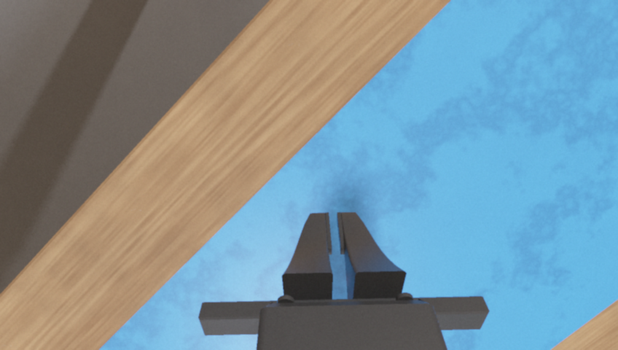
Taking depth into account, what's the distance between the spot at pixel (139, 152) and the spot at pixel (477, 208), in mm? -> approx. 257 millimetres
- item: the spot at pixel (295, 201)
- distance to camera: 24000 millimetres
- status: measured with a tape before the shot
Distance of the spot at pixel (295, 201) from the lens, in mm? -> Roughly 270 millimetres. The 24000 millimetres figure must have the wrong number or unit.
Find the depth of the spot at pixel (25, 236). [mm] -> approx. 971 millimetres
